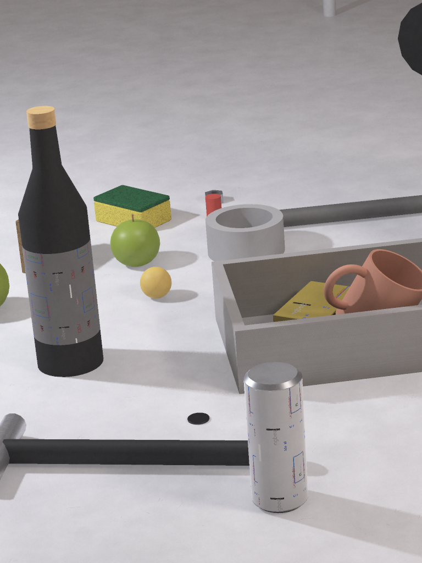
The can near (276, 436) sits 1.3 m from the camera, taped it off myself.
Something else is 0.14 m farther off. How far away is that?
It works out to 1.44 m.

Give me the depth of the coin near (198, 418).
That's 1.51 m.

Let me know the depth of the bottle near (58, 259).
1.57 m.

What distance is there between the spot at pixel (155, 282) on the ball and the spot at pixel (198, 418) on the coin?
I get 0.32 m.

